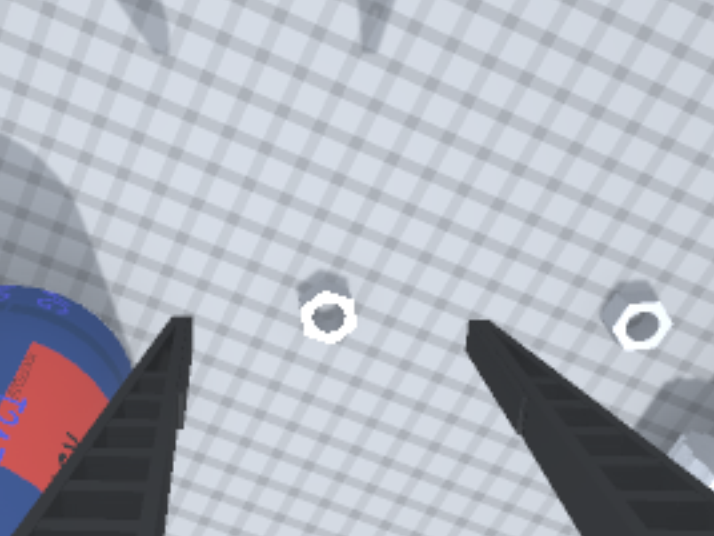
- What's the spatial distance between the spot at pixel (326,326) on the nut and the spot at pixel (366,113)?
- about 0.068 m
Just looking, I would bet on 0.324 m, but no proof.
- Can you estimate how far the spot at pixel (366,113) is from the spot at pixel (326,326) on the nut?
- about 0.068 m
